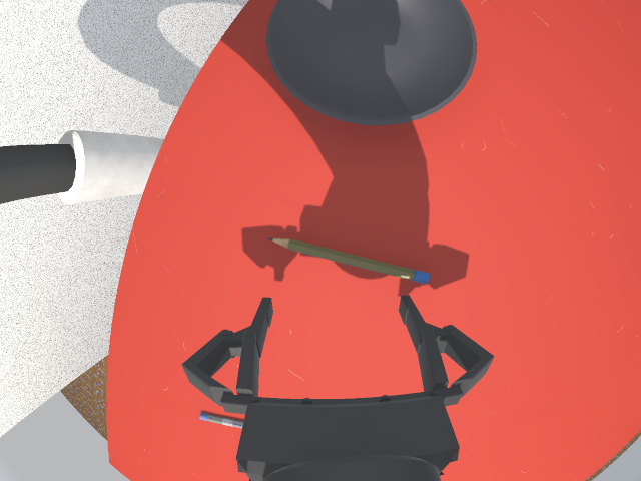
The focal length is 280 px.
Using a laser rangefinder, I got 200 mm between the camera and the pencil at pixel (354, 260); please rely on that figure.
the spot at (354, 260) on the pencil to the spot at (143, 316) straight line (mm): 251
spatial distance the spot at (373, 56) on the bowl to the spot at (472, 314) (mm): 218
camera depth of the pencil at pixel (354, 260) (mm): 200
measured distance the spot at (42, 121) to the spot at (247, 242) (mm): 456
